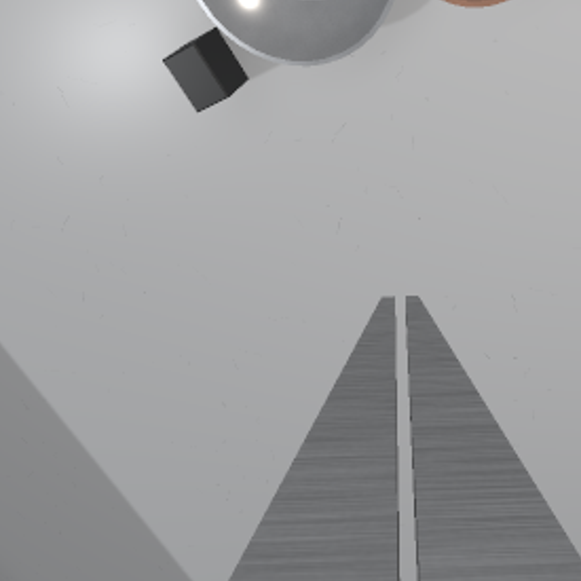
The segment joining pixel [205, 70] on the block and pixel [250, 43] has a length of 3.6 cm.
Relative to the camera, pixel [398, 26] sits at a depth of 45.2 cm.
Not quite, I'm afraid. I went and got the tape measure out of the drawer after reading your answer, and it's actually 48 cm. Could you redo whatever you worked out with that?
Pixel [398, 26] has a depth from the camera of 48 cm.
